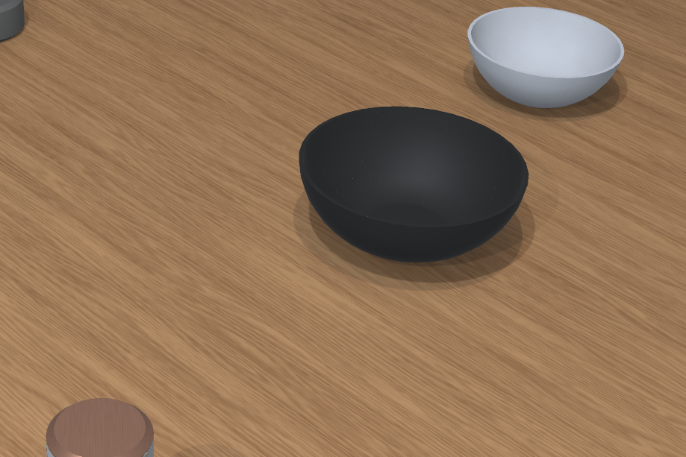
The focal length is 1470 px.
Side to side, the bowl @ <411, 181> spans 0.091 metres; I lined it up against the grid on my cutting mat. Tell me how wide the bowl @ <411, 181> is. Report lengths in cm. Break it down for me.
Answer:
Actual size = 9.1 cm, as given
No estimate is needed, so the answer is 9.1 cm.
